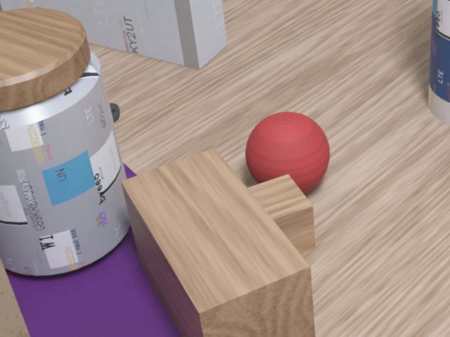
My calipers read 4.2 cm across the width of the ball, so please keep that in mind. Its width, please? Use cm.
4.2
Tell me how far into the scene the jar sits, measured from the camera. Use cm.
34.1
